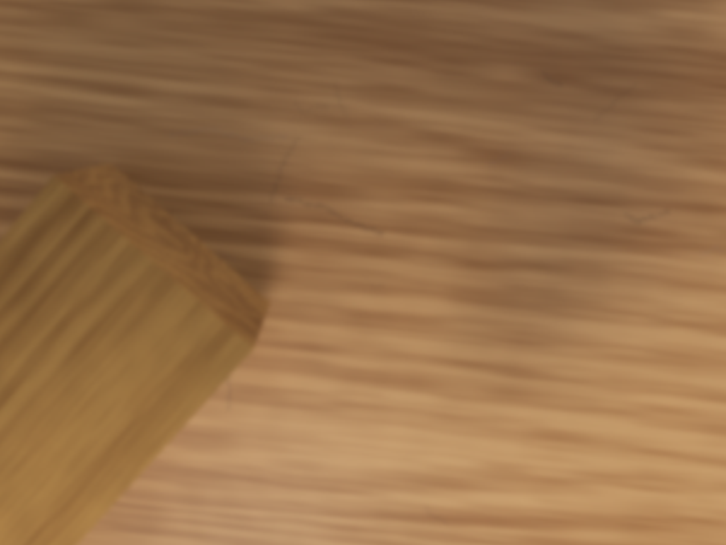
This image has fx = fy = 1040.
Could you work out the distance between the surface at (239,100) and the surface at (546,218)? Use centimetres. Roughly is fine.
About 7 centimetres apart.
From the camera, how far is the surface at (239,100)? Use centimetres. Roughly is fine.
Roughly 21 centimetres.
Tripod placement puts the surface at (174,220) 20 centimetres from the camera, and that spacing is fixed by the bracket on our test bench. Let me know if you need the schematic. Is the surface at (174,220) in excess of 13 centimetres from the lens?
Yes.
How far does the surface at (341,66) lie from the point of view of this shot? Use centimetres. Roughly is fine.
The camera is 20 centimetres from the surface at (341,66).
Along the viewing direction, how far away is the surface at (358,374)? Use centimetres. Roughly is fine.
That's 21 centimetres.
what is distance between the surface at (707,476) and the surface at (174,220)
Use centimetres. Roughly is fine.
Straight line: 12 centimetres.
